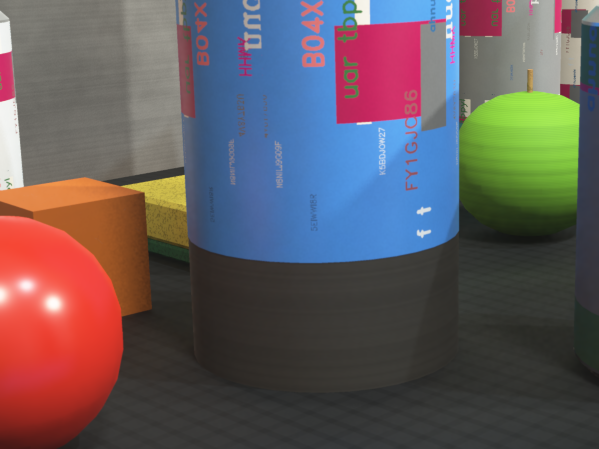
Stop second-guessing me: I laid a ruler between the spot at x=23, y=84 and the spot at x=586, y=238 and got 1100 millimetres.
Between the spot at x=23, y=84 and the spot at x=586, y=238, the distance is 1100 millimetres.
